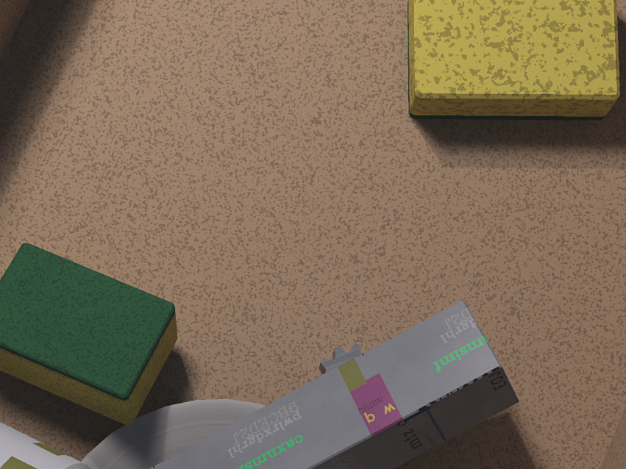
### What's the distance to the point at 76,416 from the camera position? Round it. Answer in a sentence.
The point at 76,416 sits about 0.87 m away.

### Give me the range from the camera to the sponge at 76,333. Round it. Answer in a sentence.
I'd estimate 0.83 m.

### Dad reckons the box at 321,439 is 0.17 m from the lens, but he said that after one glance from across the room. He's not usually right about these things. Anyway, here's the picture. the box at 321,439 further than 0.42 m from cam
yes

